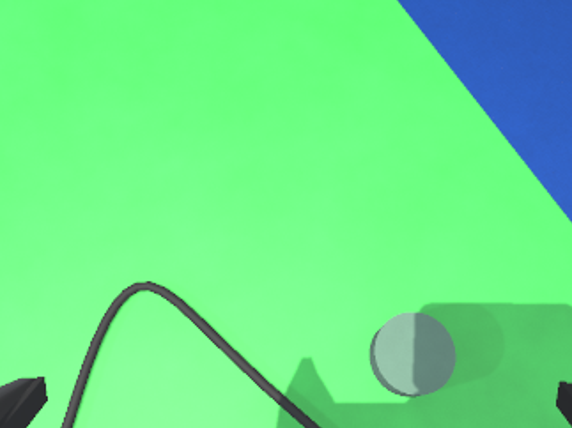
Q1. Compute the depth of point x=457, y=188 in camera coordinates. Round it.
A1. about 38 cm

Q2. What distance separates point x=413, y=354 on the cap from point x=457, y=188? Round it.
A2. about 13 cm

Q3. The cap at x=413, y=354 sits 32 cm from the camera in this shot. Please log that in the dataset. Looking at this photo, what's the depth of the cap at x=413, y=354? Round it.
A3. 32 cm

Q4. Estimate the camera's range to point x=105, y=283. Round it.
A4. about 35 cm

